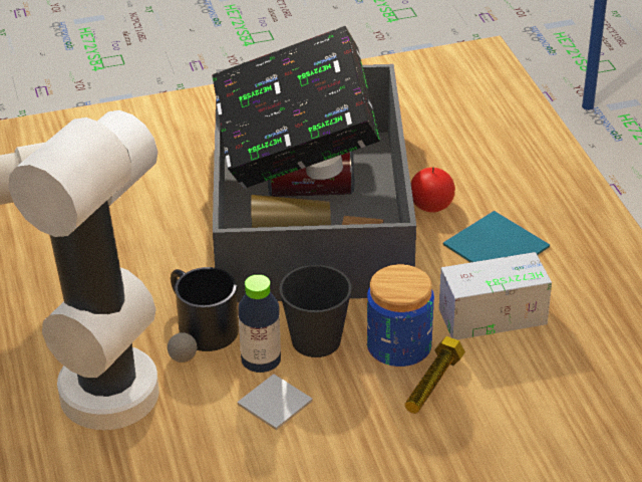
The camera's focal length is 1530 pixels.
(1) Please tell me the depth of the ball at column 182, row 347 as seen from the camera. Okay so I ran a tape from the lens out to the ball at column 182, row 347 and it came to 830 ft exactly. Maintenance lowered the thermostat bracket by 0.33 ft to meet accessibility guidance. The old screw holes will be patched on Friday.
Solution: I think there's been a mix-up: it looks like 6.3 ft, not 830 ft.
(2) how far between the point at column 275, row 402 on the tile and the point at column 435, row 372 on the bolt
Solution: Approximately 0.7 ft
